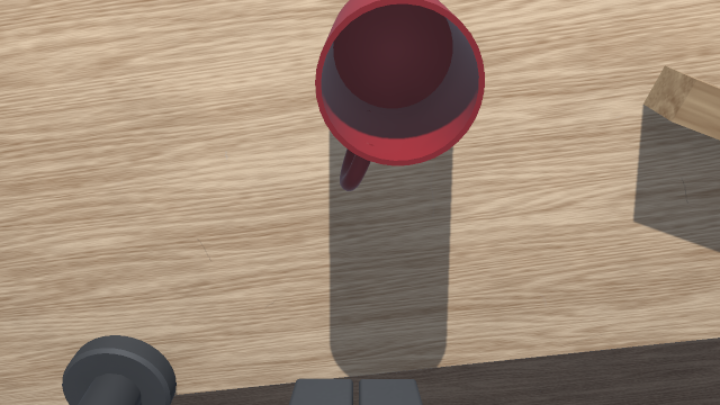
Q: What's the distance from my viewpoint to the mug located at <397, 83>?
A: 410 millimeters
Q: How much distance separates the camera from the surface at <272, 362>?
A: 511 millimeters
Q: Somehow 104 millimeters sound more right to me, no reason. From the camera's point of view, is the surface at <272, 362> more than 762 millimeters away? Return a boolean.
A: false
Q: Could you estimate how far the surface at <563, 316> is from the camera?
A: 487 millimeters
